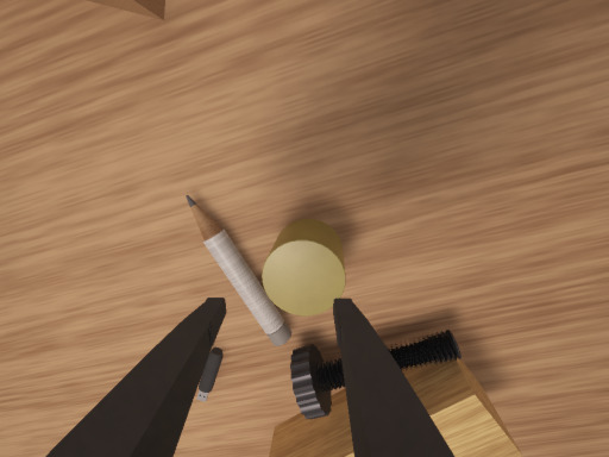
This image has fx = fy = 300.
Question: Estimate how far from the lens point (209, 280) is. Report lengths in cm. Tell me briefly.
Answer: Roughly 23.3 cm from the viewpoint.

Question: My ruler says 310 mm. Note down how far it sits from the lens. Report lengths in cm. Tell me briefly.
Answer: The answer is 31 cm.

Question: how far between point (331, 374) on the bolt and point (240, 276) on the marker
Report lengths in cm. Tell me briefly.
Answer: 12.5 cm

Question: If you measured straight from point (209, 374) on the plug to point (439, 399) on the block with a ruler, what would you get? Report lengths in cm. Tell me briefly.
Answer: I get 22.7 cm.

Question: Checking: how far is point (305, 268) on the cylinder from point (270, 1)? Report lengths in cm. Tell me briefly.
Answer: I get 20.5 cm.

